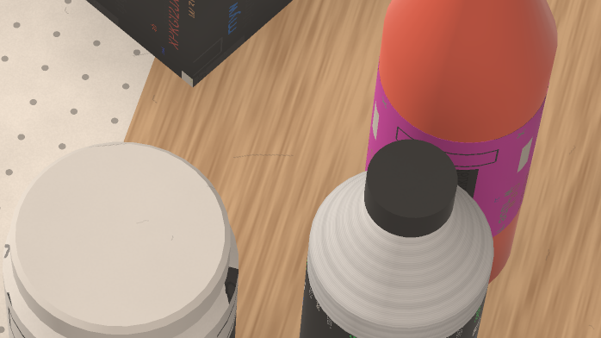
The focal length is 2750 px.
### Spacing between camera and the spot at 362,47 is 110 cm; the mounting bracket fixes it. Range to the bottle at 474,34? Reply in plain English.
Relative to the camera, the bottle at 474,34 sits at a depth of 90.6 cm.

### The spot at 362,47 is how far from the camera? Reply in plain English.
The depth at the spot at 362,47 is 110 cm.

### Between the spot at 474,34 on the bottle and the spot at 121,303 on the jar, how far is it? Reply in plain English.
Taking depth into account, the spot at 121,303 on the jar and the spot at 474,34 on the bottle are 14.6 cm apart.

